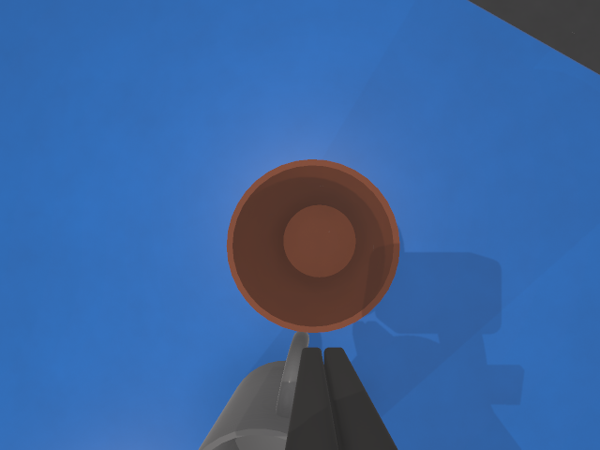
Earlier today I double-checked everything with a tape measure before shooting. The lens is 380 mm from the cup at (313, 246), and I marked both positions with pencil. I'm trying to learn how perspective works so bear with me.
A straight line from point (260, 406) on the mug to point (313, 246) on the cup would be 154 mm long.
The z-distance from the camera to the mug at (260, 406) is 286 mm.
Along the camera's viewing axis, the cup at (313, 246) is 380 mm out.
